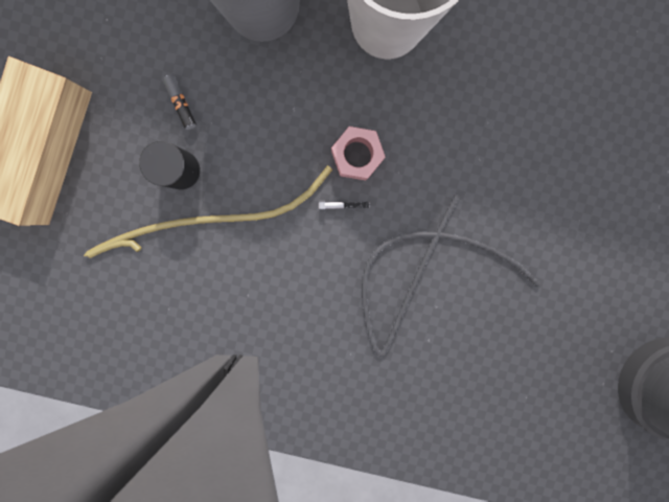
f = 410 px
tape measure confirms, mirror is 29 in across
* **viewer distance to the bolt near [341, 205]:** 14 in
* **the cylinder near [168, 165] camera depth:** 12 in
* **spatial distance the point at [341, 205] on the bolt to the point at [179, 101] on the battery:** 6 in
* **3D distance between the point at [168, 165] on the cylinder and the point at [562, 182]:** 13 in
